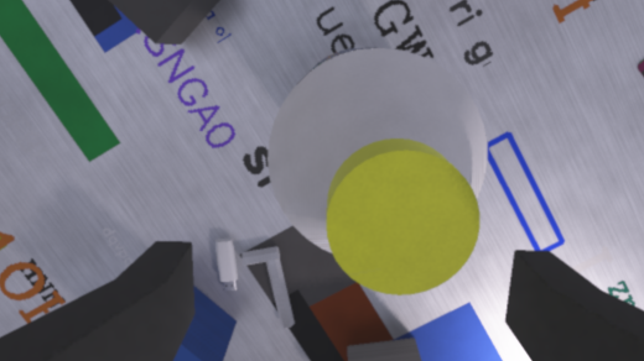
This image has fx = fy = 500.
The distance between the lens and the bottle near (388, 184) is 9.5 cm.
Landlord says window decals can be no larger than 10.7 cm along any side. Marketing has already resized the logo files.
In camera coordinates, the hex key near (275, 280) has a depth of 30 cm.
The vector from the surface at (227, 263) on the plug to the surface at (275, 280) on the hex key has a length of 3 cm.
